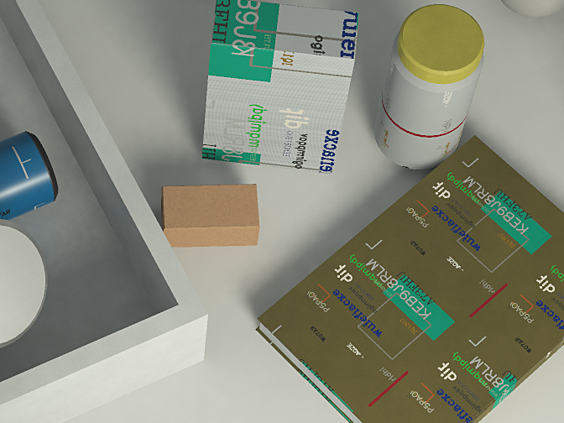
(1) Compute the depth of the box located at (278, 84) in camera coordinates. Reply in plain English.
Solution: Somewhere near 4.1 ft.
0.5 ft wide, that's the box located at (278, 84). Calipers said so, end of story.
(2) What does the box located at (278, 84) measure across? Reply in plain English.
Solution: No need to estimate: it's 0.5 ft.
